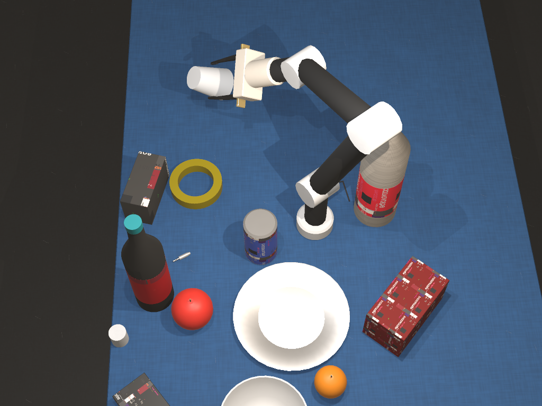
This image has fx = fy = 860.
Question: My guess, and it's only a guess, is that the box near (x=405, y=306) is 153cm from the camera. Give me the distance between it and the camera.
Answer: ~159cm

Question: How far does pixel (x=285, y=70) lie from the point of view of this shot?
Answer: ~159cm

